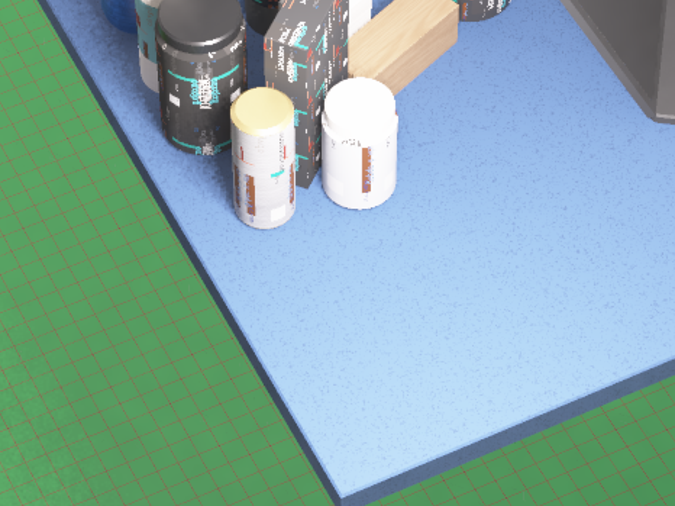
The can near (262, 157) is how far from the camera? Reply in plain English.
The depth is 2.56 meters.
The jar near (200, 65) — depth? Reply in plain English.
It's 2.59 meters away.
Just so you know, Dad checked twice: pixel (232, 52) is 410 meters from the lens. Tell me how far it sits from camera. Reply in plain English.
410 meters can't be right. It looks like about 2.6 meters.
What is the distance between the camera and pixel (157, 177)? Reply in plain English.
Pixel (157, 177) sits about 2.68 meters away.
